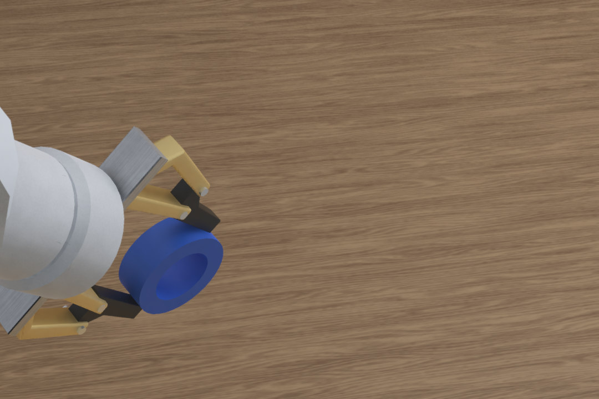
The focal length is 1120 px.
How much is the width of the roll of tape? Approx. 4.9 centimetres
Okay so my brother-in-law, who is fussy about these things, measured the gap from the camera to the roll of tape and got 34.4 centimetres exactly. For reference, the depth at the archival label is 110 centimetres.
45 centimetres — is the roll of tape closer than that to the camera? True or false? True
